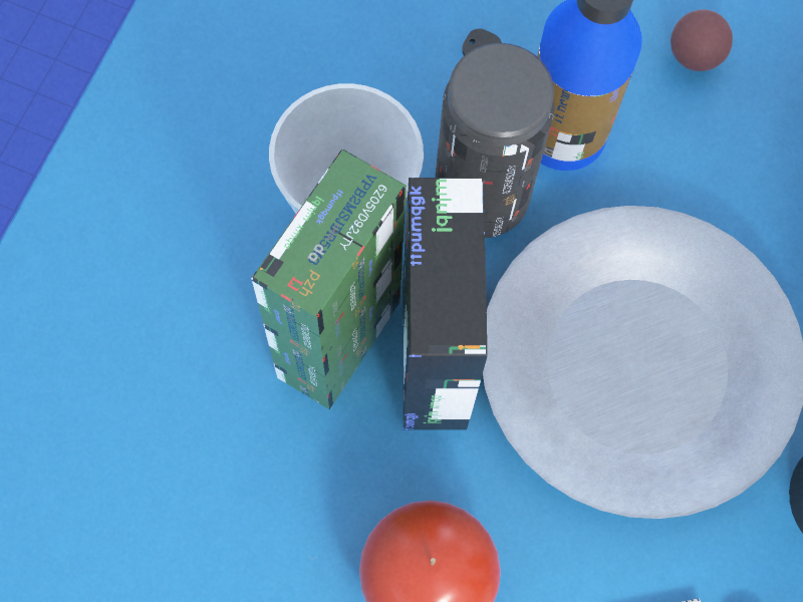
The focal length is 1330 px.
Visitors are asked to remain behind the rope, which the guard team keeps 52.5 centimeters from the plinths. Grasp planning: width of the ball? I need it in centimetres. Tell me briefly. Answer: Close to 3.9 cm.
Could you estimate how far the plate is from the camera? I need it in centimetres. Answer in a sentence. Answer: The camera is 81.6 cm from the plate.
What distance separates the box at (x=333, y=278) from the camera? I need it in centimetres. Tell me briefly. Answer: Estimated at 64.1 cm.
